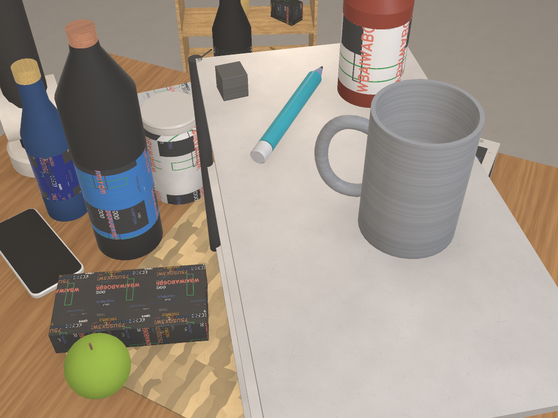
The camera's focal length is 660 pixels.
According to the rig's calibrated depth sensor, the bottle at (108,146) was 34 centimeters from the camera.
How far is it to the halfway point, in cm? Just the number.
17
